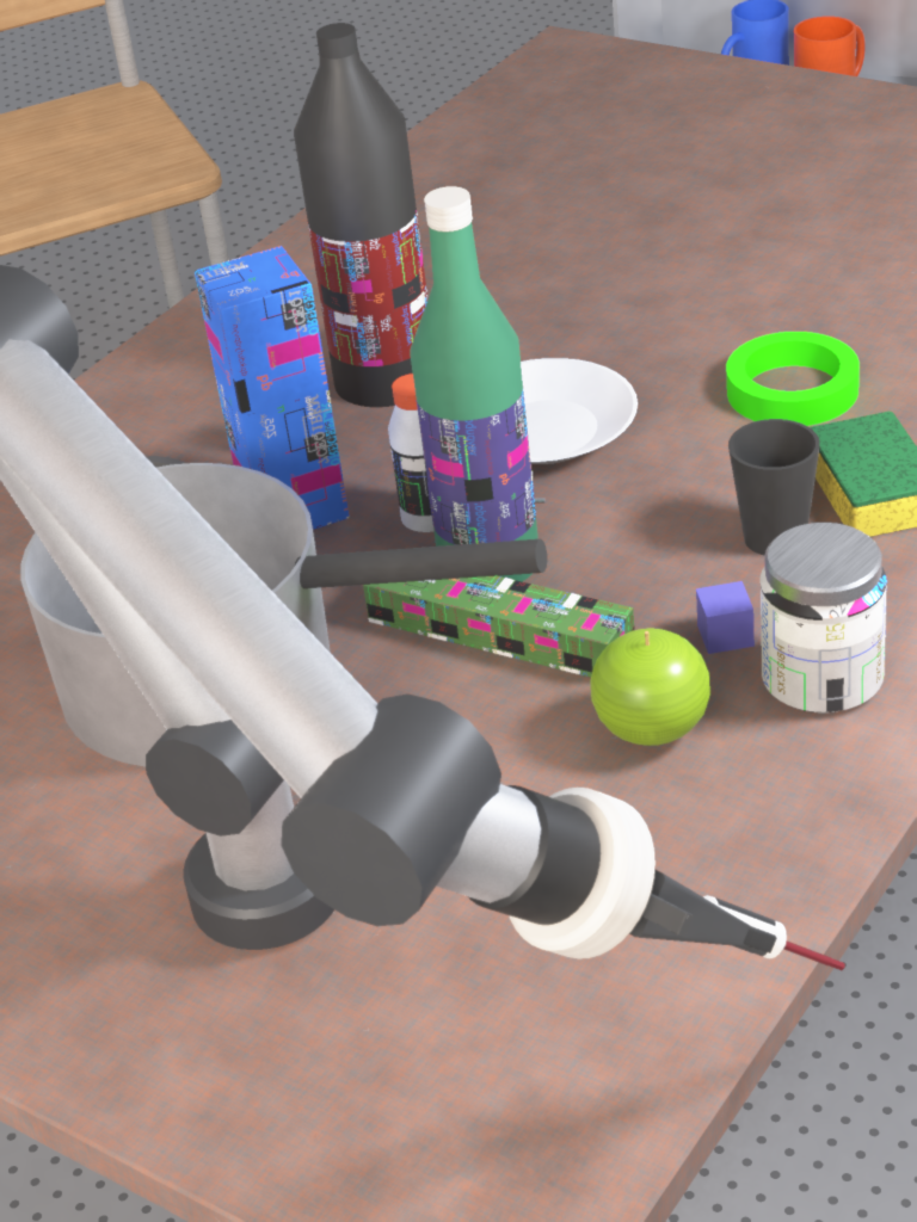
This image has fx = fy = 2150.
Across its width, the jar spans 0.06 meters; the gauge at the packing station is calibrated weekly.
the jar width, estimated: 0.06 meters
